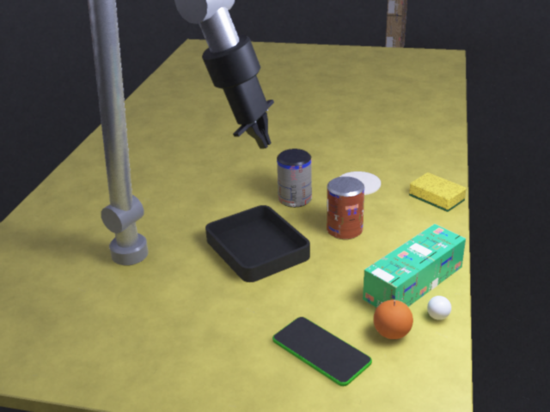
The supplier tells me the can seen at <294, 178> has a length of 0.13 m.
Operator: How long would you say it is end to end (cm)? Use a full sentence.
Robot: Along its longest axis, the can seen at <294, 178> measures 13cm.
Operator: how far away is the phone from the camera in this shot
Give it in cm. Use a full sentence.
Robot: The phone has a depth from the camera of 113.6cm.
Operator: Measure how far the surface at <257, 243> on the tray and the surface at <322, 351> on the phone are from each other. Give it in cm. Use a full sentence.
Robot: The Euclidean distance from the surface at <257, 243> on the tray to the surface at <322, 351> on the phone measures 34.5cm.
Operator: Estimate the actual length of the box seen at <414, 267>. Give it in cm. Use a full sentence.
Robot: The longest visible dimension of the box seen at <414, 267> is 22.4cm.
